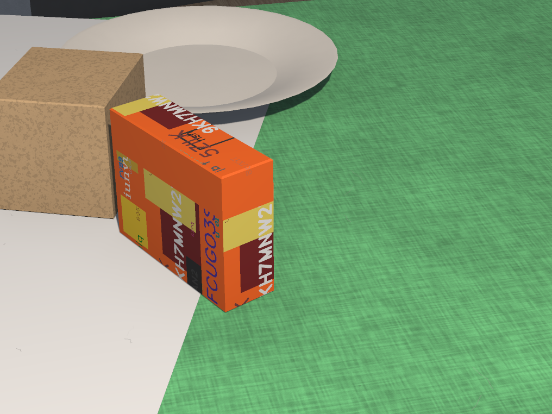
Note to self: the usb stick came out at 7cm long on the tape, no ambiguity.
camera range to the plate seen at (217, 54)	78cm
